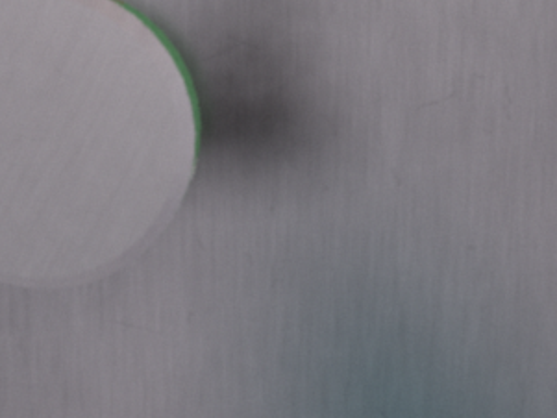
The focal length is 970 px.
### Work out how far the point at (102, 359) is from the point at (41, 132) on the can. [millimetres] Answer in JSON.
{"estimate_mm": 85}

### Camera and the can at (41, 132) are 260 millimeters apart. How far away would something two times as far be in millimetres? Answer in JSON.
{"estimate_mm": 520}

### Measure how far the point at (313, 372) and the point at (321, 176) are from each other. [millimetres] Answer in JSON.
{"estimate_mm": 64}

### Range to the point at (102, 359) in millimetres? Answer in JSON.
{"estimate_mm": 309}

